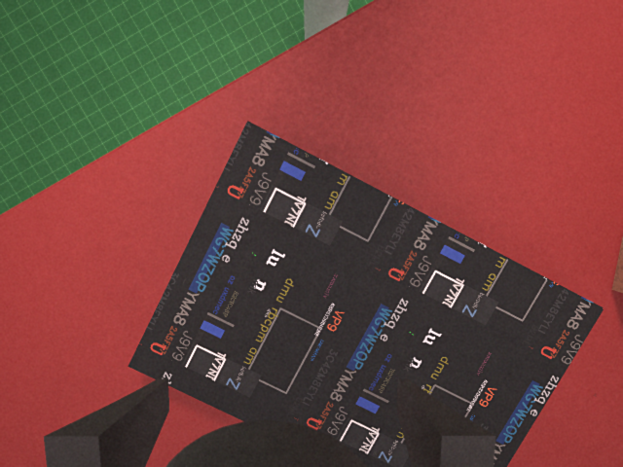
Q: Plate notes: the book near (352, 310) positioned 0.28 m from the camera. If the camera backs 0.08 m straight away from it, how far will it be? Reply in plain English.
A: Going by the figure you gave, it's 0.36 m.
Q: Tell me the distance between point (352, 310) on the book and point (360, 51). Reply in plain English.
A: In the real scene, point (352, 310) on the book and point (360, 51) are separated by 0.194 m, point to point.
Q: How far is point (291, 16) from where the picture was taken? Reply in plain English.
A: Measured from the camera, point (291, 16) is 1.363 m away.
